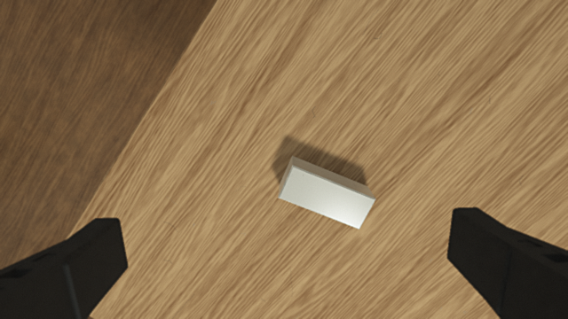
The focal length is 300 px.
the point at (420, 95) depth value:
24.6 cm
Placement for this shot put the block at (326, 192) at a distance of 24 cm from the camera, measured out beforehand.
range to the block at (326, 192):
24 cm
